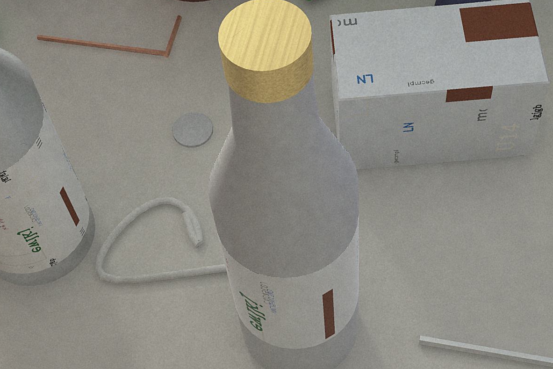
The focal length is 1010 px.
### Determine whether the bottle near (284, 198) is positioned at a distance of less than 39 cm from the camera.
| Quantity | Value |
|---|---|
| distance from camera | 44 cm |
no

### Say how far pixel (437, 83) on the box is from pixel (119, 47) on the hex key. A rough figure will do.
25 cm

